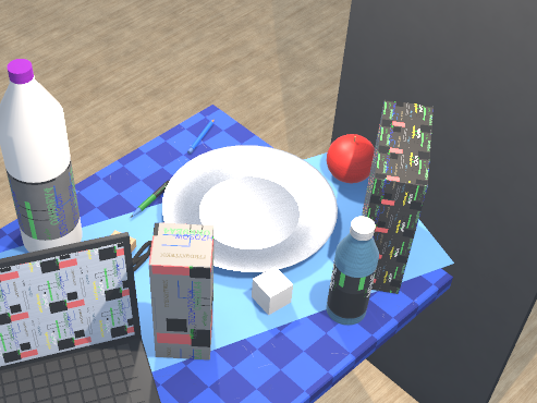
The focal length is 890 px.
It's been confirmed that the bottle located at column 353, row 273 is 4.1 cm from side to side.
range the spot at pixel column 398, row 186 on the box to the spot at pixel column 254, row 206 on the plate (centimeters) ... 24.4
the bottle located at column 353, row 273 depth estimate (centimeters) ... 90.5
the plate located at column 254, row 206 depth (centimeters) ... 108.1
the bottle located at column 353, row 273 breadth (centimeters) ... 4.1
